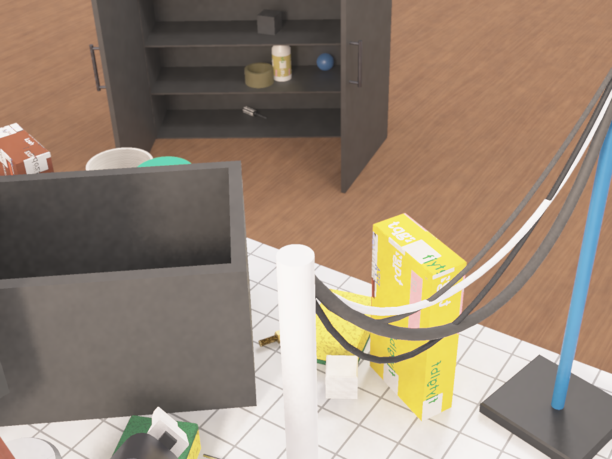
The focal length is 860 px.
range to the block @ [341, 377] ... 86cm
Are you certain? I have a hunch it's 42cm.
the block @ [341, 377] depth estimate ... 86cm
